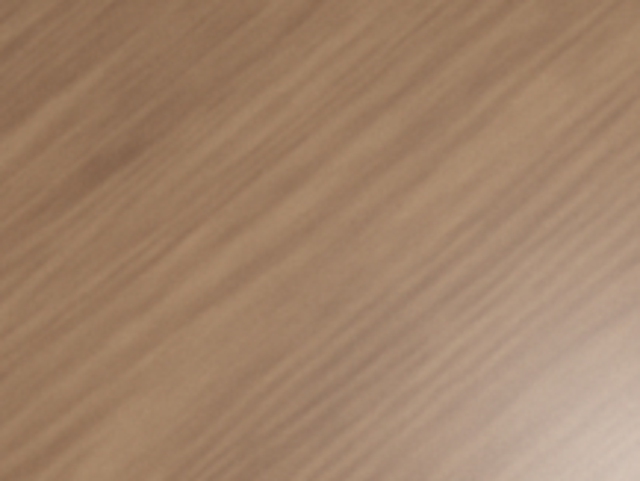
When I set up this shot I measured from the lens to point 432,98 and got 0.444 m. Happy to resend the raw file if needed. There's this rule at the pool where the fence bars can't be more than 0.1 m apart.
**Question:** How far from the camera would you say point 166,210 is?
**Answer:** The depth is 0.464 m.

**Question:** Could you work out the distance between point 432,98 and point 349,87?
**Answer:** 0.026 m

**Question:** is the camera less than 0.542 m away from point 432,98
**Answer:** Yes

